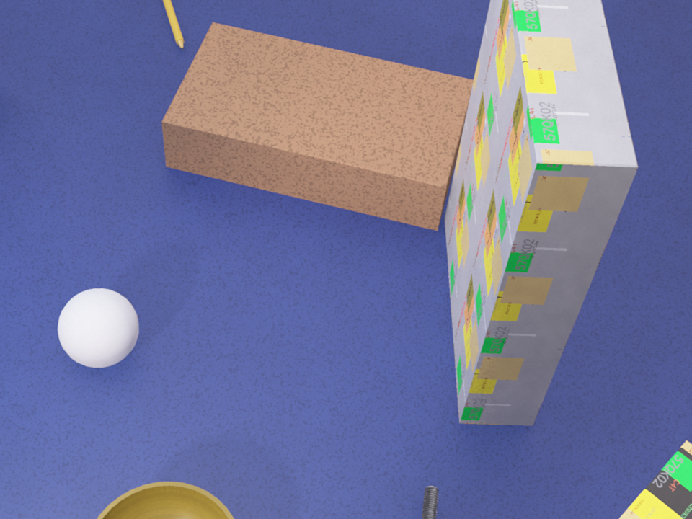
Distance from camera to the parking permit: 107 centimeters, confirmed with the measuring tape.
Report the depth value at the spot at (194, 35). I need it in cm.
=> 101.9 centimeters
